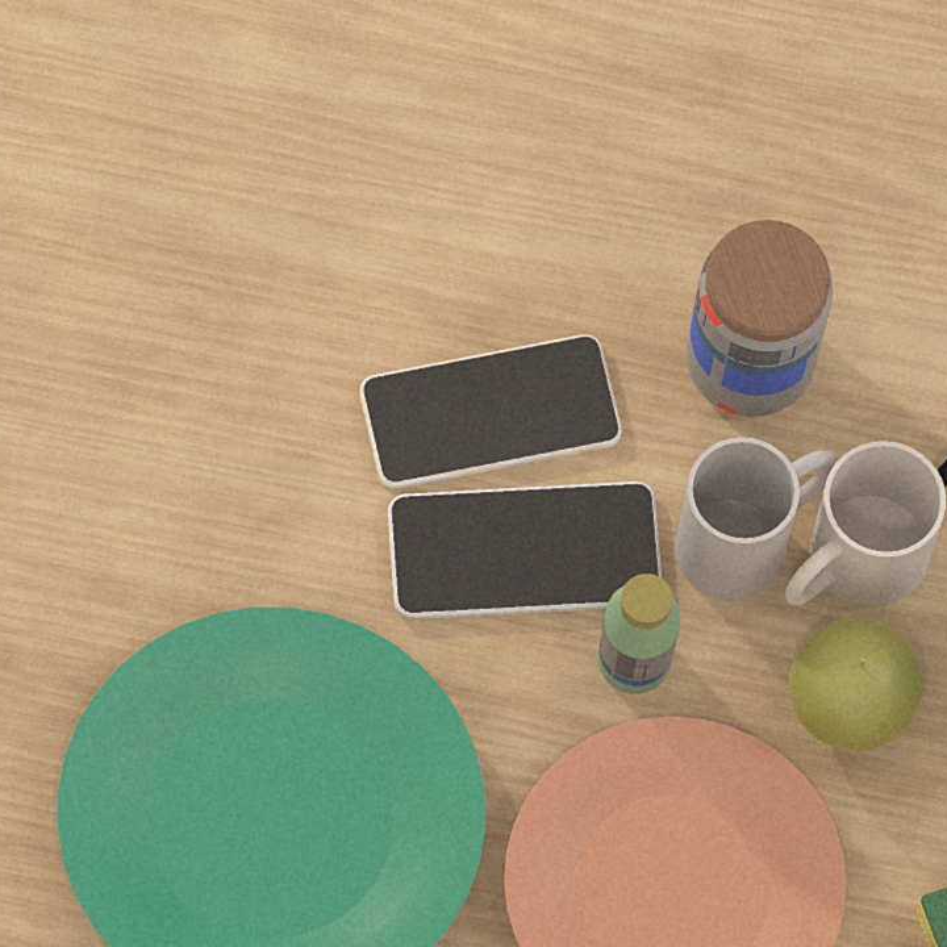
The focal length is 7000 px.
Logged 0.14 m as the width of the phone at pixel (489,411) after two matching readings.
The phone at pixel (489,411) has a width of 0.14 m.
